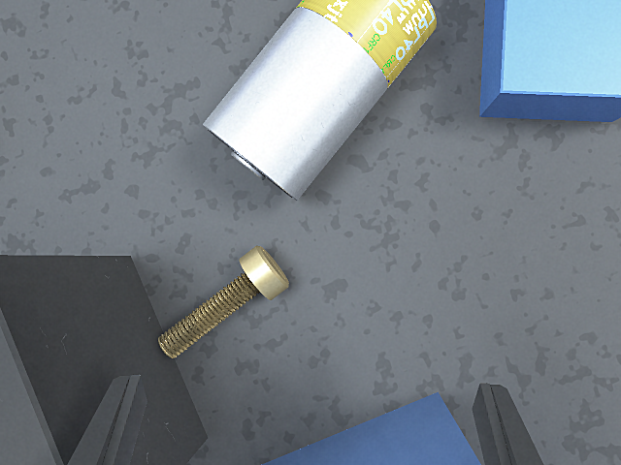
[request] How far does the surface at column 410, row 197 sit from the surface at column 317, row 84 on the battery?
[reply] My estimate is 4.8cm.
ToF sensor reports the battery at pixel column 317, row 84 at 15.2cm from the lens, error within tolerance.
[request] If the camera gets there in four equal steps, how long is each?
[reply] That would be 3.8cm.
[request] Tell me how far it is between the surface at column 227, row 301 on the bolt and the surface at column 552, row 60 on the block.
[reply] I get 11.2cm.
